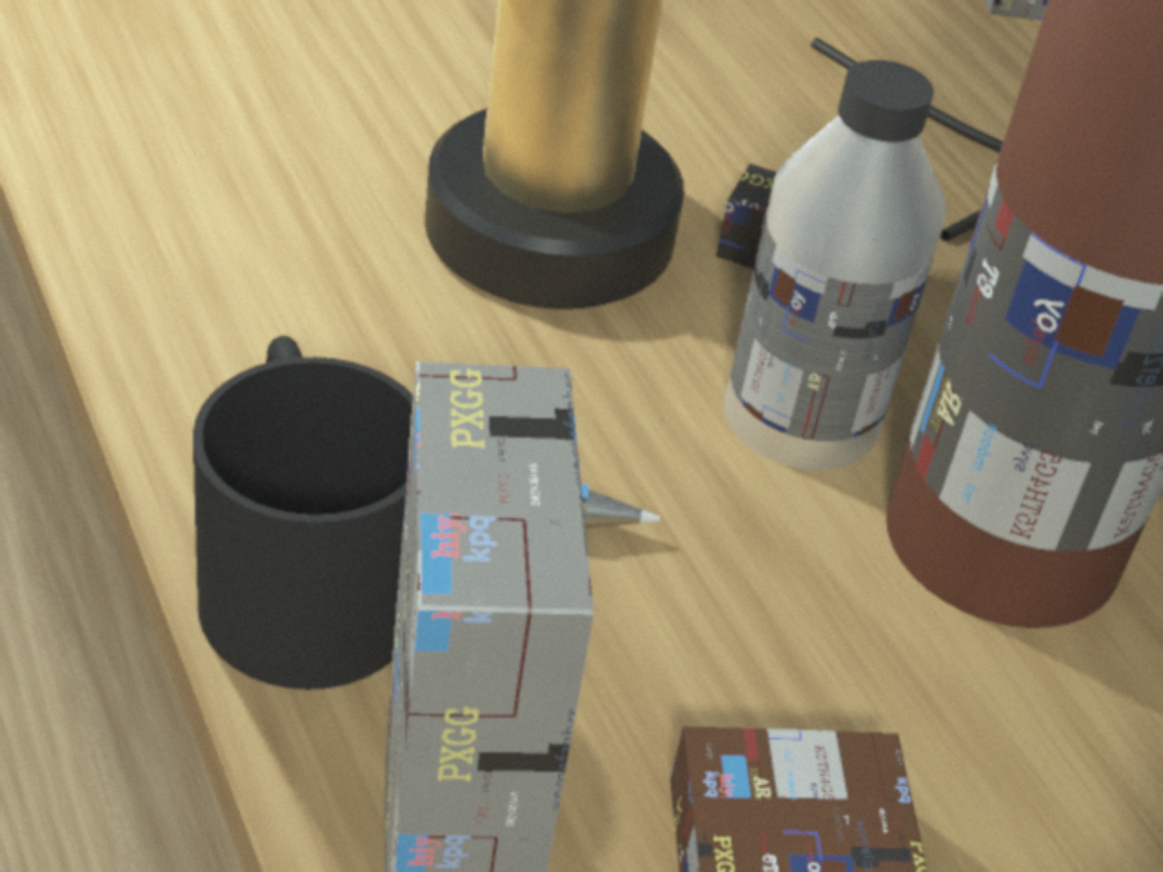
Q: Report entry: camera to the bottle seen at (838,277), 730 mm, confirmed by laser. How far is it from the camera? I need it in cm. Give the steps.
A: Depth ≈ 73.0 cm (from the question)
Answer: 73.0 cm
